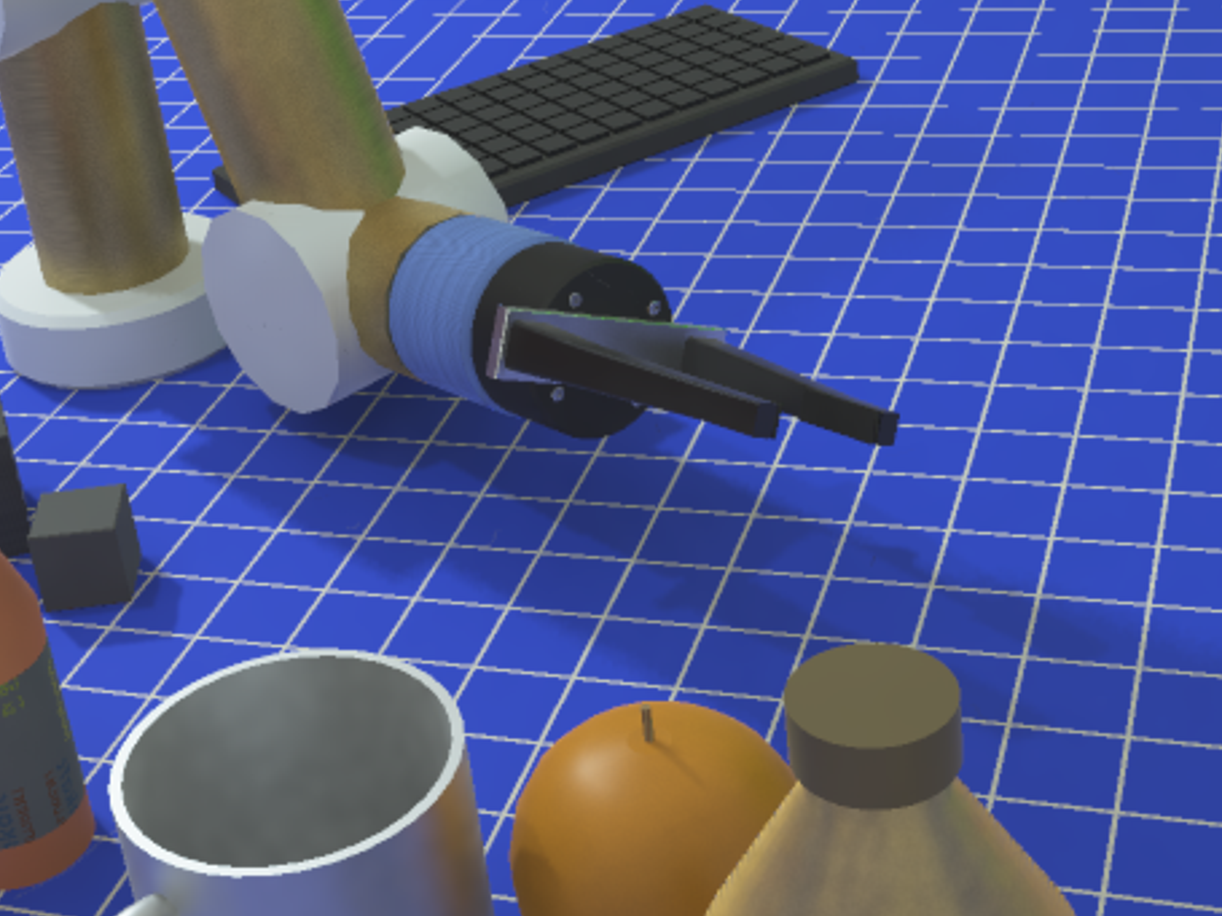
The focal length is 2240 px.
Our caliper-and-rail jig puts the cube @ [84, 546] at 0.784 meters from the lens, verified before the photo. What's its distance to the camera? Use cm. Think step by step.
Depth = 78.4 cm (your figure)
So the depth is 78.4 cm.
